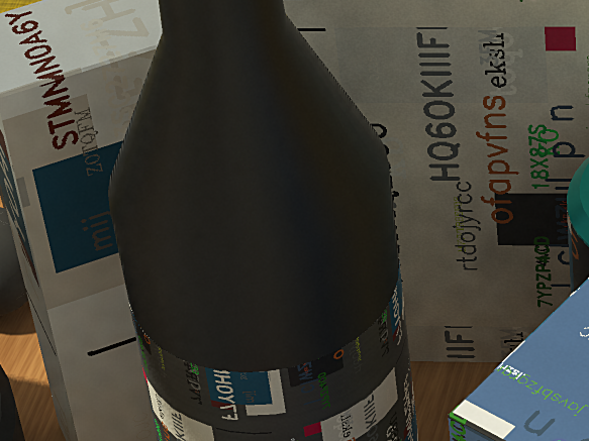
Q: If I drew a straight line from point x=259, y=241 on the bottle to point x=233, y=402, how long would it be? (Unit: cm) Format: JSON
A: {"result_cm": 5.7}
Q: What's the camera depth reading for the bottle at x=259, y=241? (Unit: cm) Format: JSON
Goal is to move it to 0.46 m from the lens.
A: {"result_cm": 65.3}
